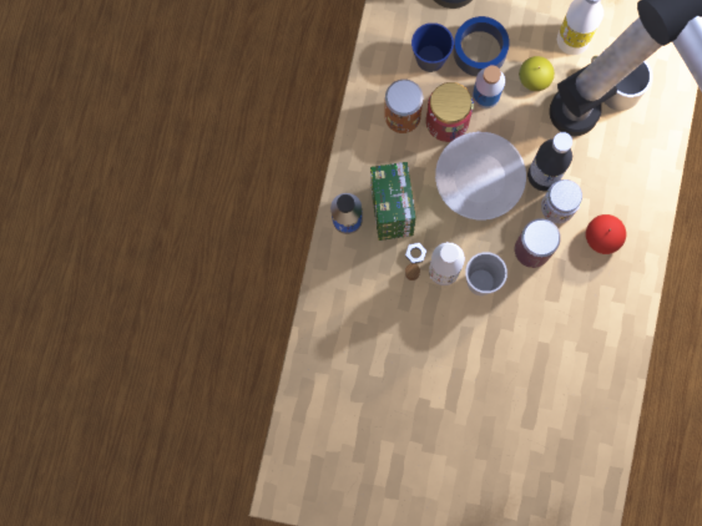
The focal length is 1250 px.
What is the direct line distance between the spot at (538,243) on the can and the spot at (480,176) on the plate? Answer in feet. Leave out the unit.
0.7
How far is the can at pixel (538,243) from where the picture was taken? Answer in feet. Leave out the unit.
6.9
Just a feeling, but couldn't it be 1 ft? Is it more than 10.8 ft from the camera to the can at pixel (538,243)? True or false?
false
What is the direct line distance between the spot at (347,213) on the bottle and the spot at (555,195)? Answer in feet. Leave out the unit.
1.2
